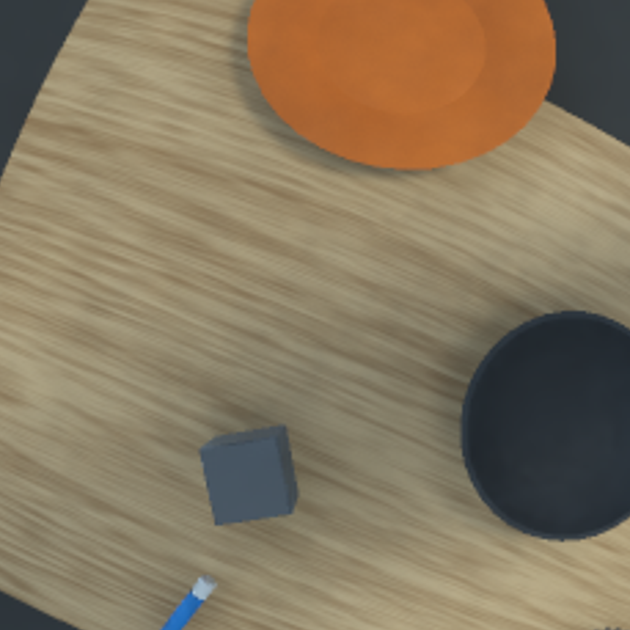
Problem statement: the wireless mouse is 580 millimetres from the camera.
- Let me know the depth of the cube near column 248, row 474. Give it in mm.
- Roughly 266 millimetres from the viewpoint.
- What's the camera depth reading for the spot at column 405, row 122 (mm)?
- 297 millimetres.
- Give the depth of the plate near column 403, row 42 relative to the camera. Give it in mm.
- The plate near column 403, row 42 sits about 302 millimetres away.
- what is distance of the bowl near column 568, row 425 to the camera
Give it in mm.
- 290 millimetres, roughly.
